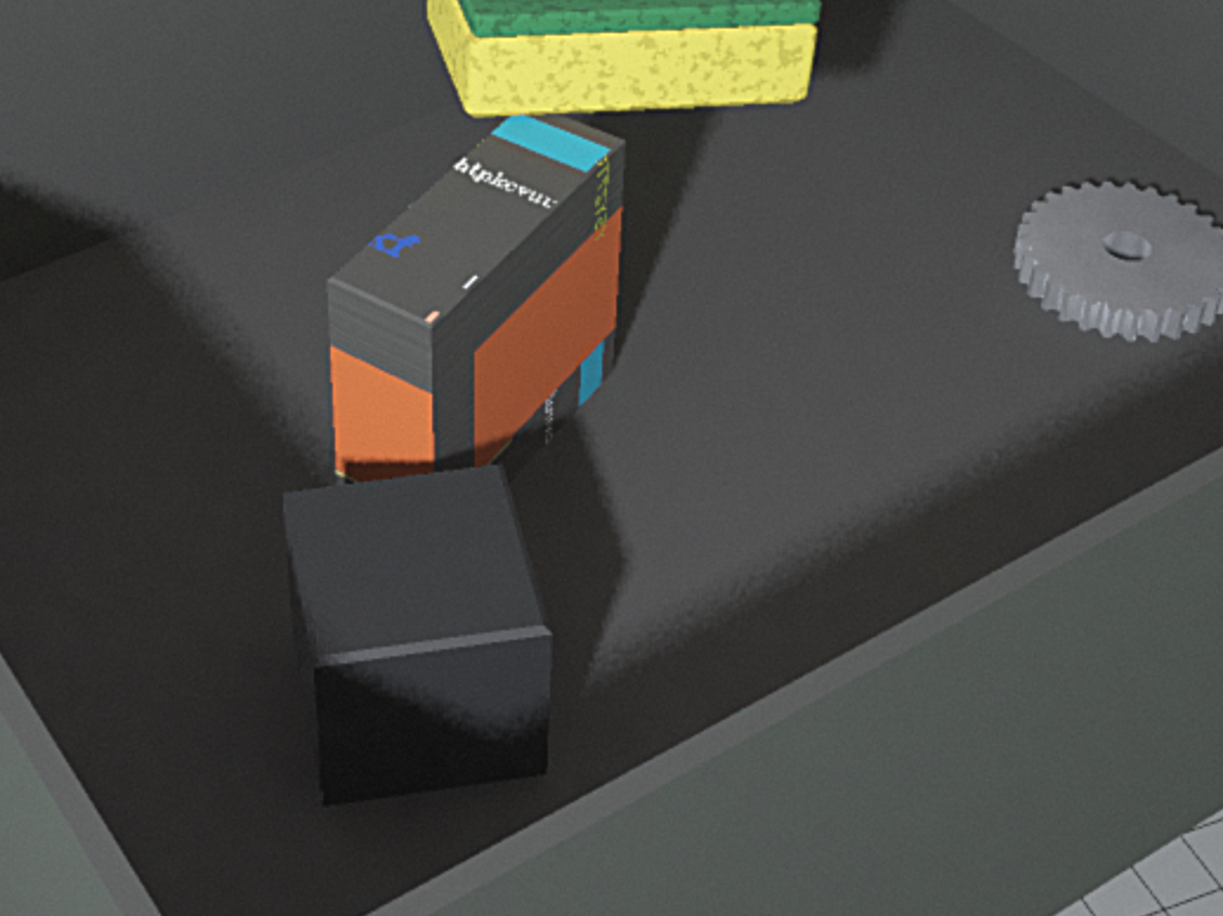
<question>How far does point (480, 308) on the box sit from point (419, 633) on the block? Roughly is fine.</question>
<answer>around 3 inches</answer>
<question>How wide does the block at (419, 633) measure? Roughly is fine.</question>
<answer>around 2 inches</answer>
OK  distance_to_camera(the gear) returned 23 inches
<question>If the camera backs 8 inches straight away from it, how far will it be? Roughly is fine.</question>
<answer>31 inches</answer>
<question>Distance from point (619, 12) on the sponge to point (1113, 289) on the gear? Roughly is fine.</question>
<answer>around 6 inches</answer>
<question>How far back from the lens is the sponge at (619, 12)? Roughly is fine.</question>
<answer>around 21 inches</answer>
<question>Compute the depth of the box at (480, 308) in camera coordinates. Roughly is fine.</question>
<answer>around 20 inches</answer>
